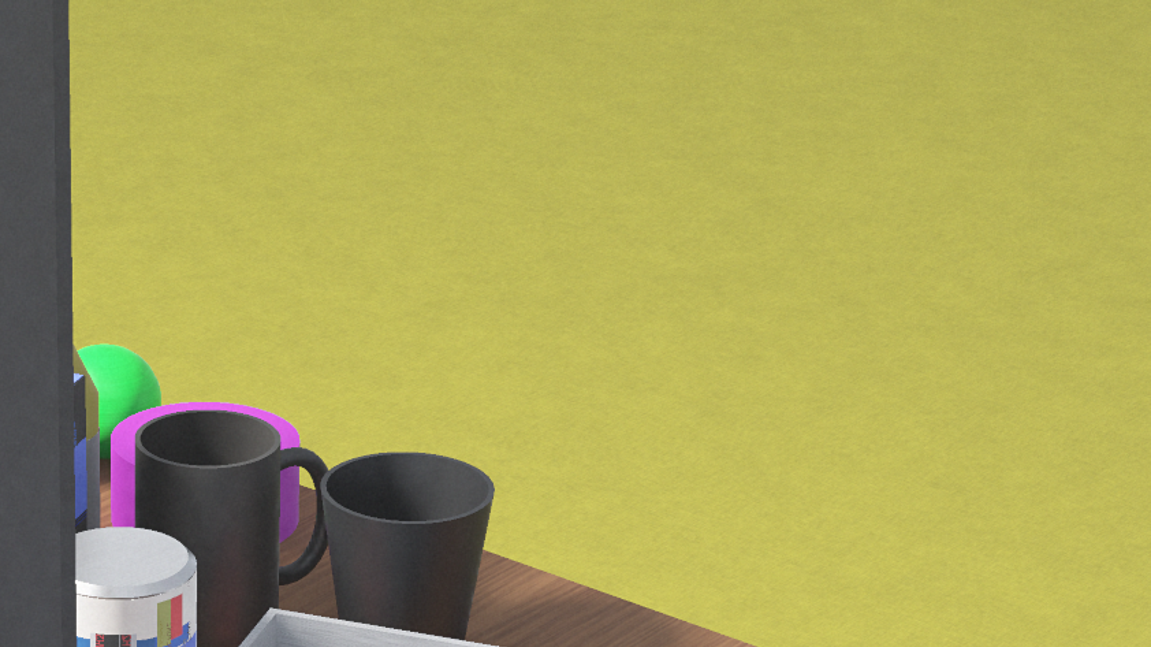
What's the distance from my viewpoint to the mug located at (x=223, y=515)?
1.8 meters.
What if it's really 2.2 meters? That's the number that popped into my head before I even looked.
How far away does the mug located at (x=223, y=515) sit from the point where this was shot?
Roughly 1.8 meters from the viewpoint.
